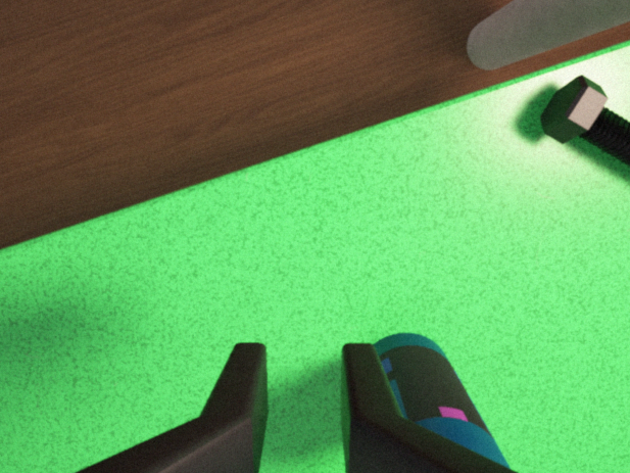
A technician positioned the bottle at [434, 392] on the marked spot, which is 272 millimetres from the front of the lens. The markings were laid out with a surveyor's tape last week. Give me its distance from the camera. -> 272 millimetres
